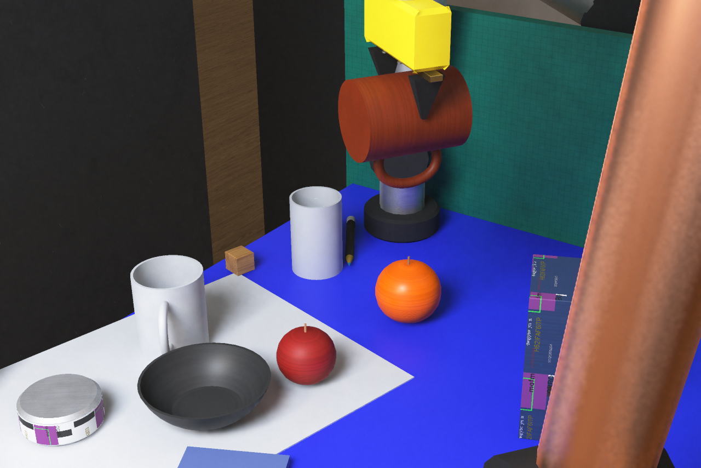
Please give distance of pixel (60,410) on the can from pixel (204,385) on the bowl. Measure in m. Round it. 0.16
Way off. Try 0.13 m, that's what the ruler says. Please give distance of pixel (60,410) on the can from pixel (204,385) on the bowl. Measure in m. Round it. 0.13
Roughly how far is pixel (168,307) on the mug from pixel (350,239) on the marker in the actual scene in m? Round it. 0.29
